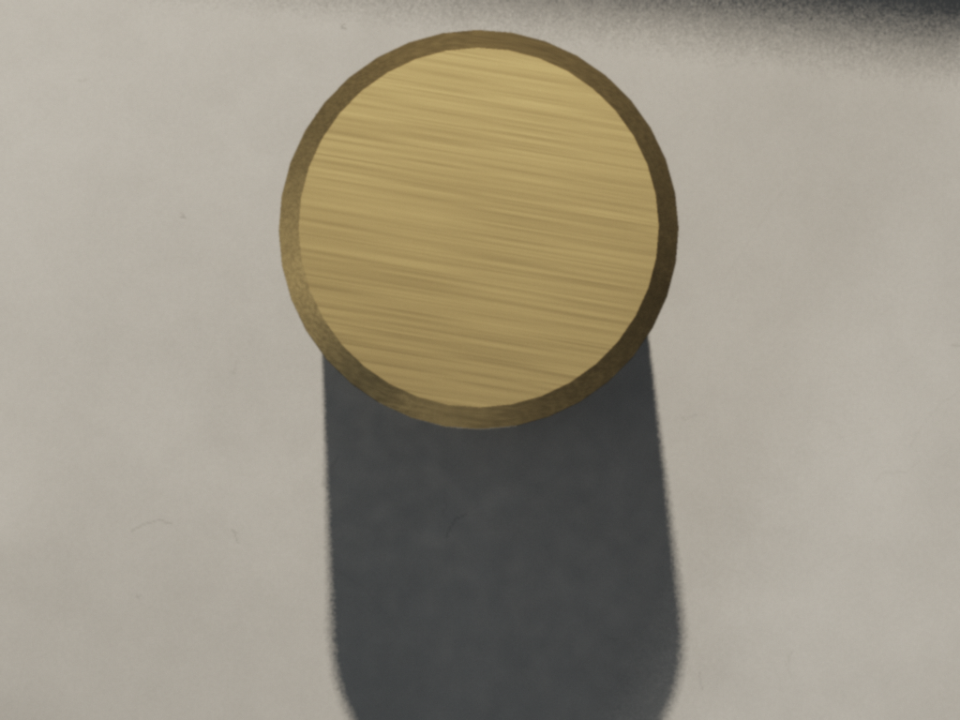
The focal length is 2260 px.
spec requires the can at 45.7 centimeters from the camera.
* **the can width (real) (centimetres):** 7.4
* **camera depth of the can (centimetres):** 41.4
